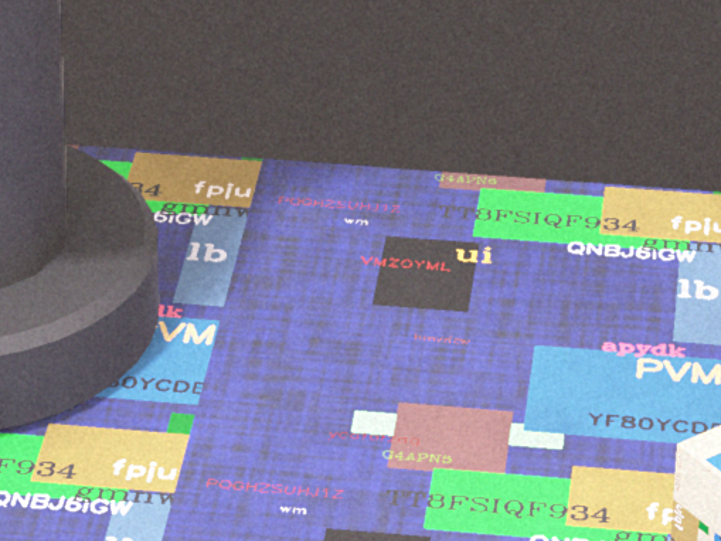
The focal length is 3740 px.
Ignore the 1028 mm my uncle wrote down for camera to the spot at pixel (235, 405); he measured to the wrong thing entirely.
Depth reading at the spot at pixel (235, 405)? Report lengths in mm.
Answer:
1163
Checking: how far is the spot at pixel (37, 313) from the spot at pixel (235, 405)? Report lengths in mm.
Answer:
70
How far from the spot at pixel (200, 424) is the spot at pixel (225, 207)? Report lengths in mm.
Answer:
125
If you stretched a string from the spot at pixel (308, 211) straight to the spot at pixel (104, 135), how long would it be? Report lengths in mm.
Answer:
1563
